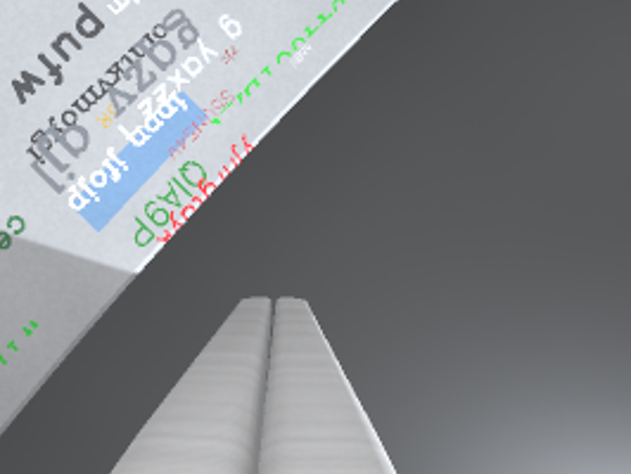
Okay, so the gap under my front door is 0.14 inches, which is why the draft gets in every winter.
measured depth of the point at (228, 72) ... 4 inches
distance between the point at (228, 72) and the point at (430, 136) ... 3.2 inches
